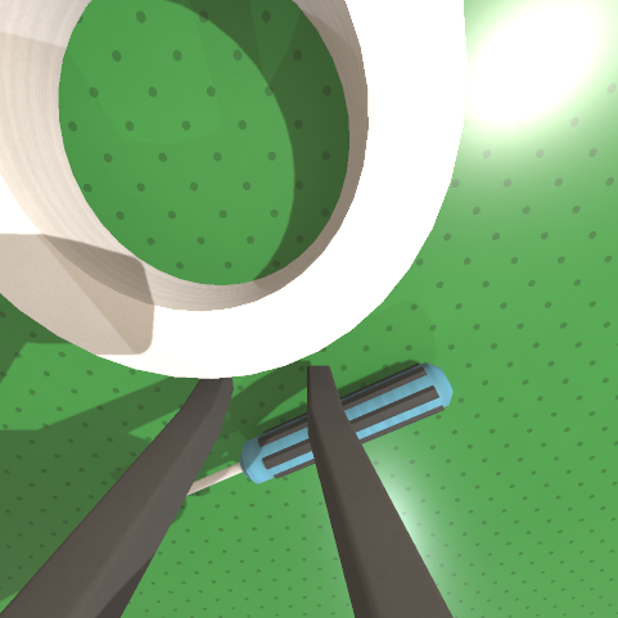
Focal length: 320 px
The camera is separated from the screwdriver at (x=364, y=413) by 10.2 centimetres.
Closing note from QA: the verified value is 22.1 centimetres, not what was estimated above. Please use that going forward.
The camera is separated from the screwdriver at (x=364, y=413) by 22.1 centimetres.
